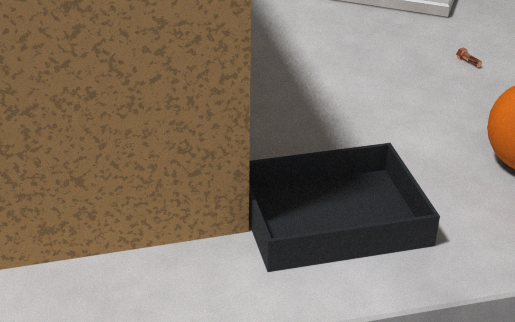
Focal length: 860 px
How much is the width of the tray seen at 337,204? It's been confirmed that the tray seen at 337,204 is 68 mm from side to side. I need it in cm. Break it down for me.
Physical size ≈ 6.8 cm (as stated)
So the width is 6.8 cm.
